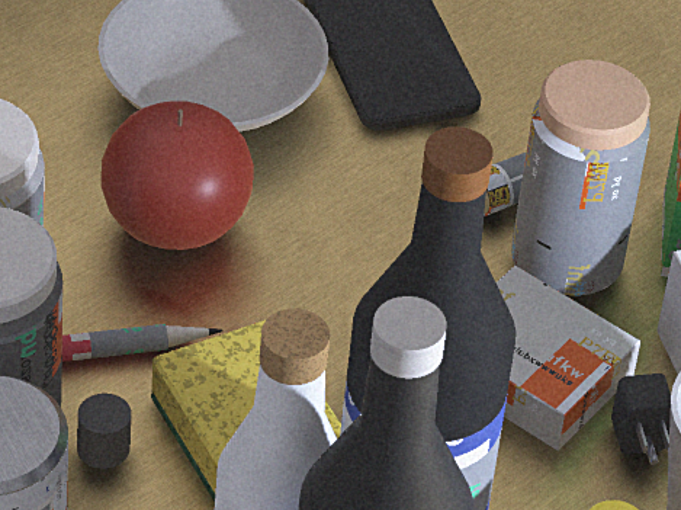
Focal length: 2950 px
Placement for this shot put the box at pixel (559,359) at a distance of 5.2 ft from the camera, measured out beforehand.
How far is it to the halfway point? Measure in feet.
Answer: 2.6 ft
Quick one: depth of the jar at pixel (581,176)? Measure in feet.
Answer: 5.2 ft
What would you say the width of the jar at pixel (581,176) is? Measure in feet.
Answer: 0.2 ft
